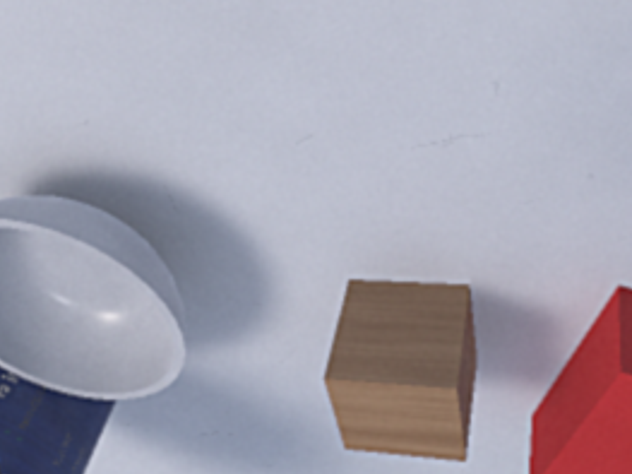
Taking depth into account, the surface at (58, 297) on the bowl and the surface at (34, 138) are 0.065 metres apart.
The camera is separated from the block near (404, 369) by 0.229 metres.
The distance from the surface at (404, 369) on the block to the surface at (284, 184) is 0.058 metres.
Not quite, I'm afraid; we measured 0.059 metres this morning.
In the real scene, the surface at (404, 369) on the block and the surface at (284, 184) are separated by 0.059 metres, point to point.
